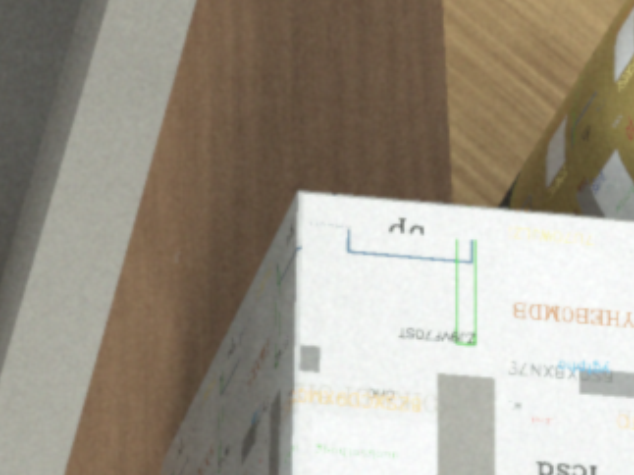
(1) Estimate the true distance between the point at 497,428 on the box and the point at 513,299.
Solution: roughly 25 mm
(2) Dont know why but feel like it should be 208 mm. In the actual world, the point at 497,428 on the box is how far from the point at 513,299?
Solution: Roughly 25 mm.
